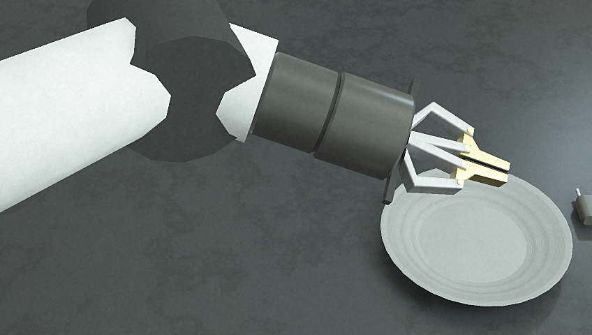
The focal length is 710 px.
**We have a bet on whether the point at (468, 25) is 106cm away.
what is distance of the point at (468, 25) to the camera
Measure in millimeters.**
1138

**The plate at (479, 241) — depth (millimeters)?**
801

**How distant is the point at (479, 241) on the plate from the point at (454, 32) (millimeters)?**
443

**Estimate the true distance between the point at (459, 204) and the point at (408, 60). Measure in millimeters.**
309

